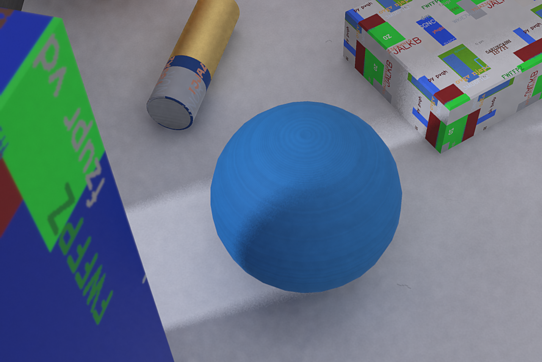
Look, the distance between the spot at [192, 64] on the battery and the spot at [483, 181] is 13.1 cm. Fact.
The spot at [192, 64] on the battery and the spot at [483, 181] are 13.1 cm apart.
